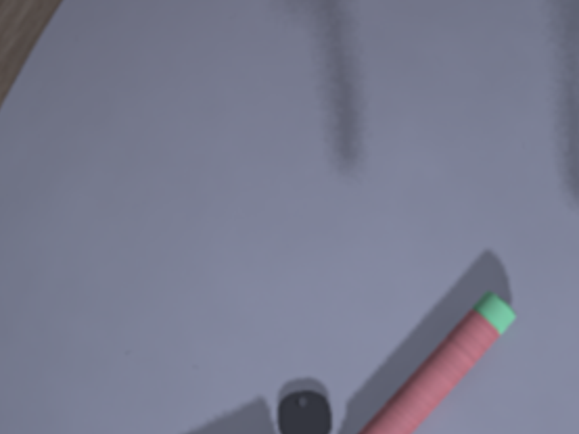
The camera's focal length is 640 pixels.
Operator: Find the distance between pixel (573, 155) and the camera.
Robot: In camera coordinates, pixel (573, 155) has a depth of 243 mm.
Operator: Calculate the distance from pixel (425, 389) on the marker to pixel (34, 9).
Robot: Measured point to point, pixel (425, 389) on the marker and pixel (34, 9) are 1800 mm apart.
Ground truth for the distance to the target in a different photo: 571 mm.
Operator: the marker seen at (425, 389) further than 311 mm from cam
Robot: No
